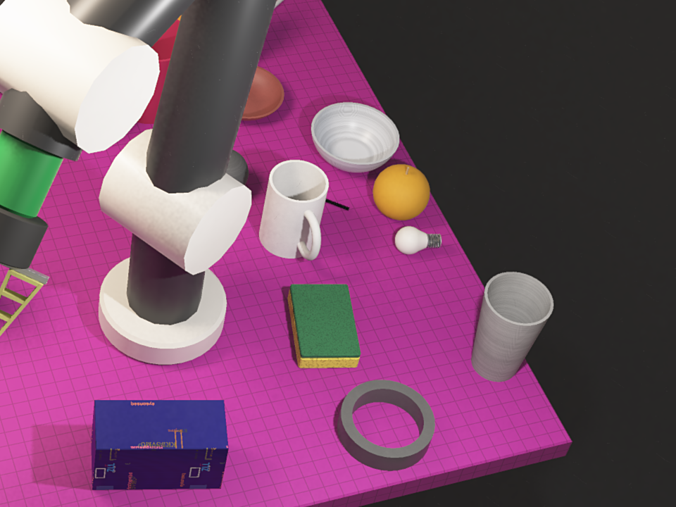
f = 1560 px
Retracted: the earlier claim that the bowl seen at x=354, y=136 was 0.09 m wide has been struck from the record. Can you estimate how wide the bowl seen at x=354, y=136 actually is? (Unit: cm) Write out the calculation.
Depth ≈ 190.0 cm
Endpoints: (313, 137), (398, 137)
Apparent size = 398 - 313 = 85 px
Physical size = depth * apparent size / focal length = 190.0 * 85 / 1560 = 10.4 cm
